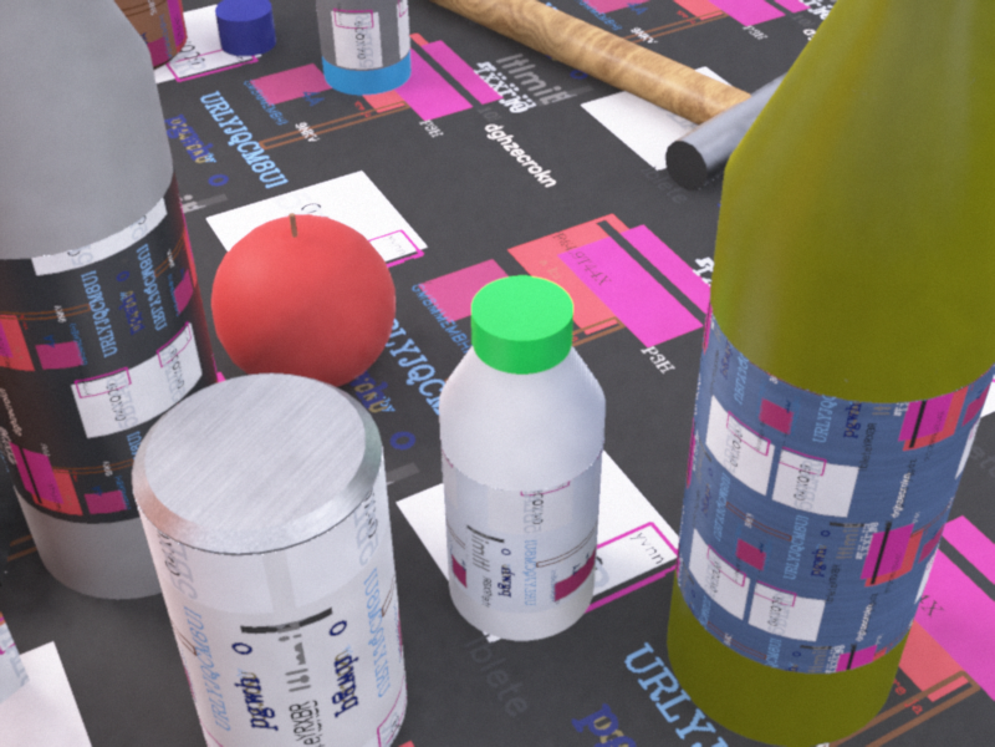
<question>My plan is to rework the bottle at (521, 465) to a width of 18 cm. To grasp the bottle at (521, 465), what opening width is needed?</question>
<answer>That'd be about 5 cm.</answer>
